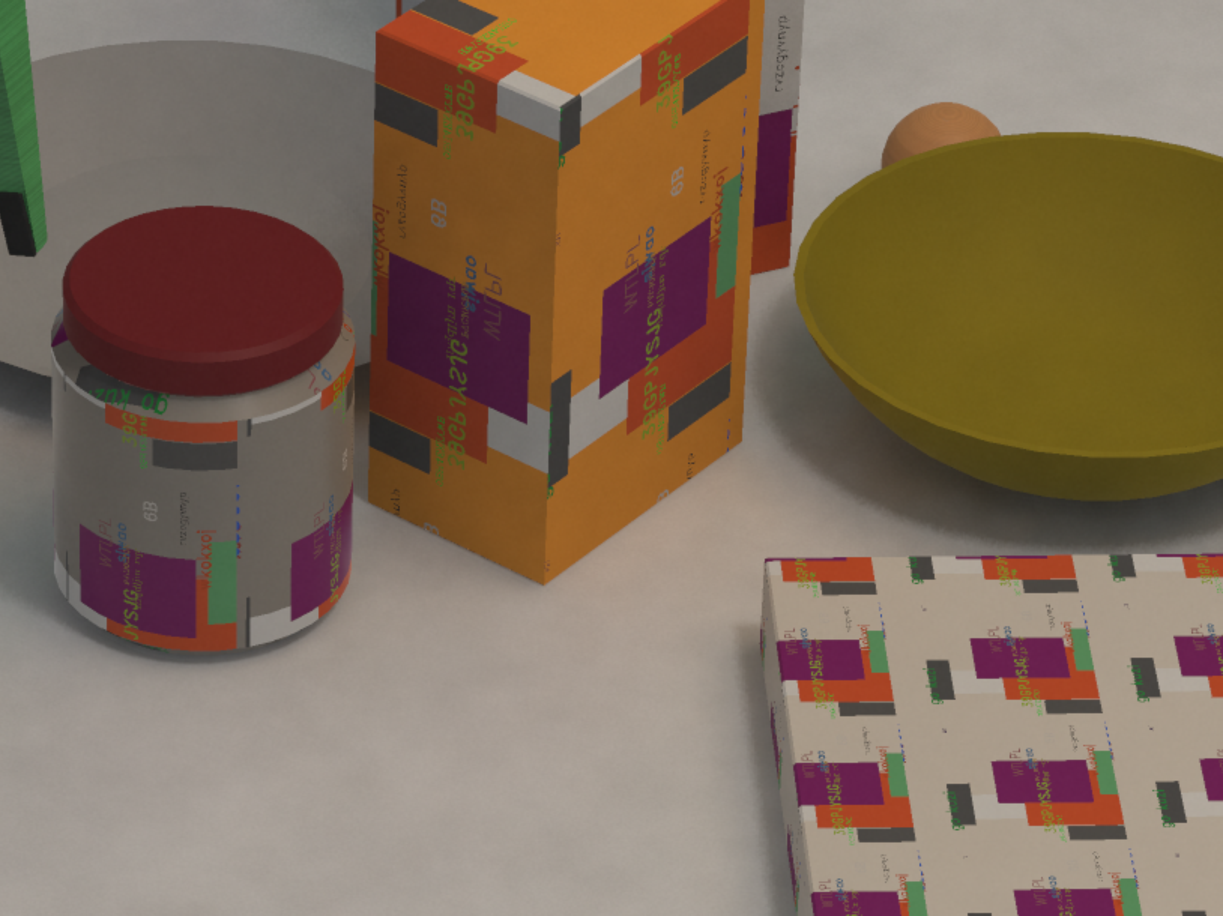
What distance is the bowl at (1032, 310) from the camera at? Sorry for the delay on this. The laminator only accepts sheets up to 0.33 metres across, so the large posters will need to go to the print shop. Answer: 2.27 metres.
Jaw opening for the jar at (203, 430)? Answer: 0.08 metres.
